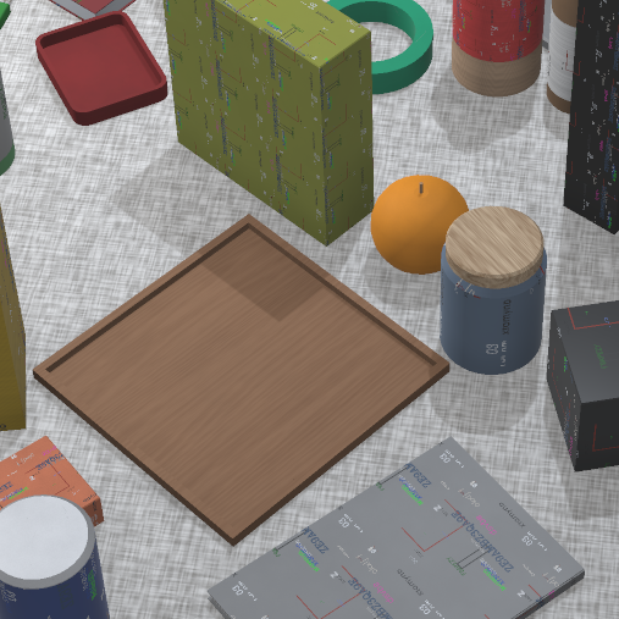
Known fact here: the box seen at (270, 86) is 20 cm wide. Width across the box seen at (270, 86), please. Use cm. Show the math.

Physical size ≈ 20.0 cm, as given
No estimate is needed, so the answer is 20.0 cm.
